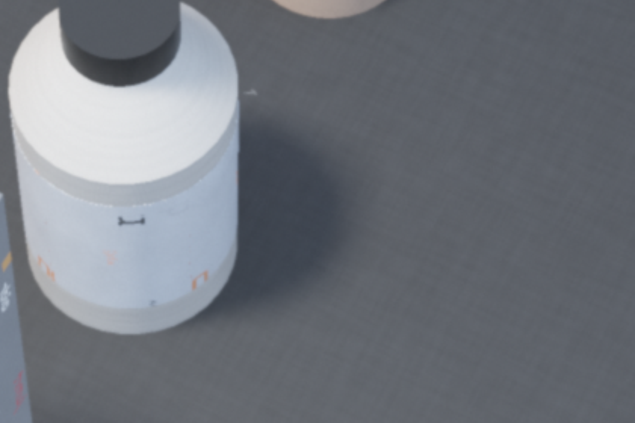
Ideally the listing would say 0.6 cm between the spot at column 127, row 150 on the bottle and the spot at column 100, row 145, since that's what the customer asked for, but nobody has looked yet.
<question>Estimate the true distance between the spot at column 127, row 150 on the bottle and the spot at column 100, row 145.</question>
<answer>Approx. 0.7 cm</answer>
